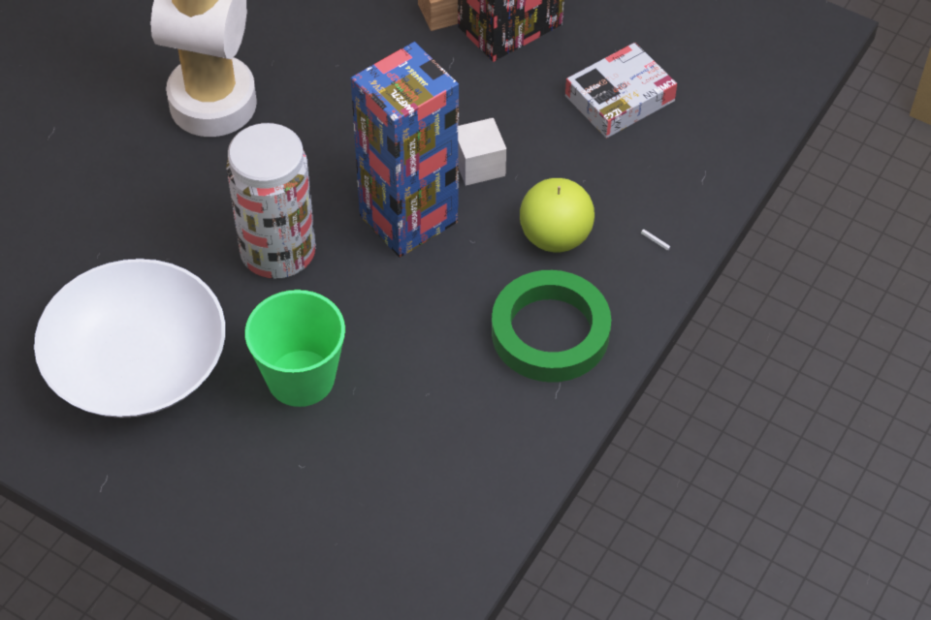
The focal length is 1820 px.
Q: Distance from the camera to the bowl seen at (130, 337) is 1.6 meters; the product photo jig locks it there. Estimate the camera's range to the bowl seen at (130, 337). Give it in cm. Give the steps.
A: Depth ≈ 160.0 cm (as stated)
Answer: 160.0 cm
